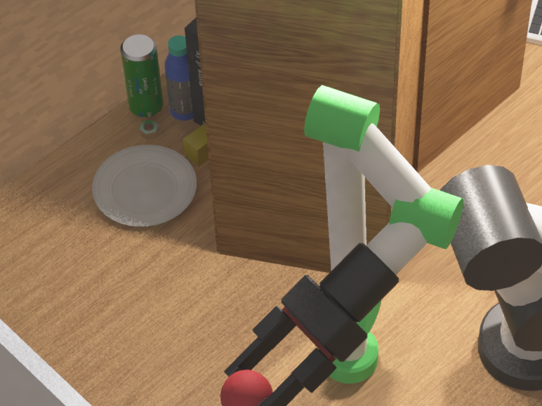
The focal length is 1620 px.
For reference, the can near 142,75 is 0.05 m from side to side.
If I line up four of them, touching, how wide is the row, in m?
0.2 m.
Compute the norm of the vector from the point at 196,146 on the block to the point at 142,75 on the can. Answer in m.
0.13 m.
